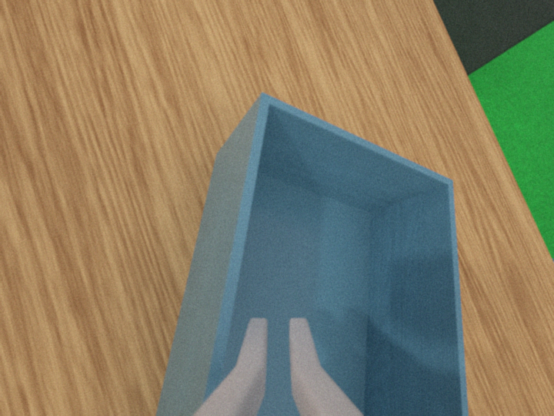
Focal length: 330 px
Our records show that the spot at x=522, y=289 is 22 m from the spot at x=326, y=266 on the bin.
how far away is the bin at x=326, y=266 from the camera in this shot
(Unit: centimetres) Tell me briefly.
Estimated at 21 centimeters.

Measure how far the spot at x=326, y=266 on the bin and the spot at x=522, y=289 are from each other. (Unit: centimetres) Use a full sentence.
Roughly 22 centimeters. The 22 m figure must have the wrong number or unit.

